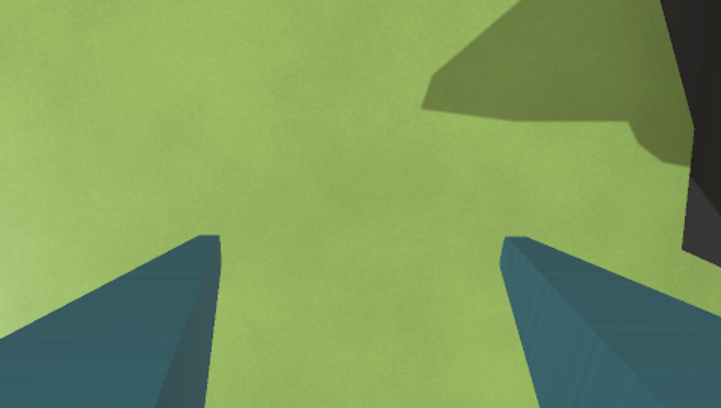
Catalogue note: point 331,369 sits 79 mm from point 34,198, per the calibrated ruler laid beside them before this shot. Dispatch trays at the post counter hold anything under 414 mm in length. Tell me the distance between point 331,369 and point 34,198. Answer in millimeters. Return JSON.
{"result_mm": 79}
